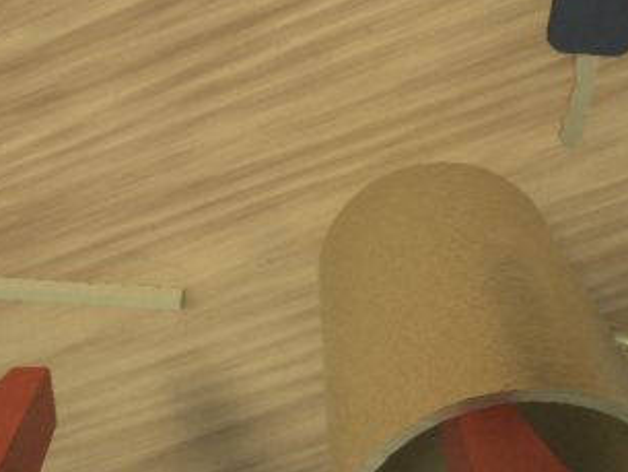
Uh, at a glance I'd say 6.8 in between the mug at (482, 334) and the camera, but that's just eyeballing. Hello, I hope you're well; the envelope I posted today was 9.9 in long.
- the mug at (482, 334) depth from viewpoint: 6.9 in
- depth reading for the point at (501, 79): 9.6 in
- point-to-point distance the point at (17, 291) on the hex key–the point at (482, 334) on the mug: 6.1 in
